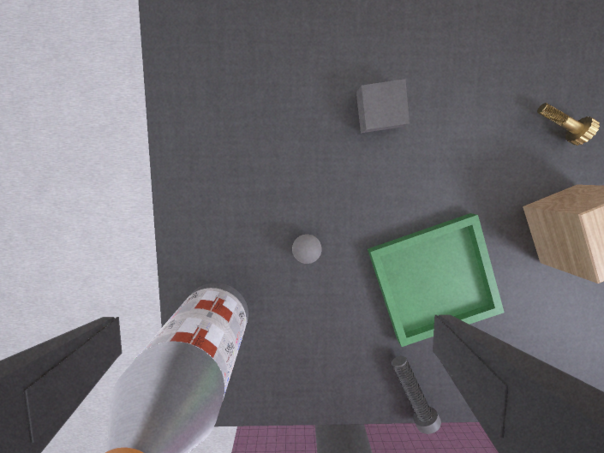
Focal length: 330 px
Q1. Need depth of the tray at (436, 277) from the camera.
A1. That's 0.32 meters.

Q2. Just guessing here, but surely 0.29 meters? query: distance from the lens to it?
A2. 0.32 meters, roughly.

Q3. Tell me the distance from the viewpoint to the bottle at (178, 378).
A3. About 0.18 meters from the camera.

